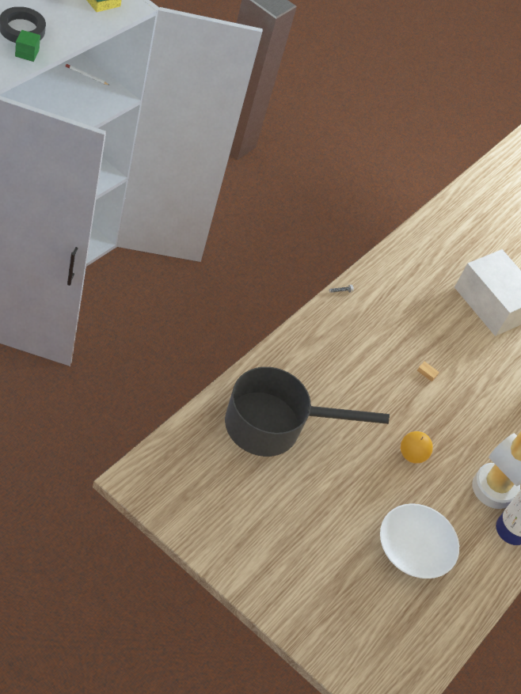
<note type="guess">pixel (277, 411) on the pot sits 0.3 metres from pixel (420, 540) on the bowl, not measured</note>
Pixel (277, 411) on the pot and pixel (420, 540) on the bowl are 0.4 metres apart.
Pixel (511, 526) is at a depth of 2.5 metres.
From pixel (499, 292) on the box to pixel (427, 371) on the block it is 0.3 metres.
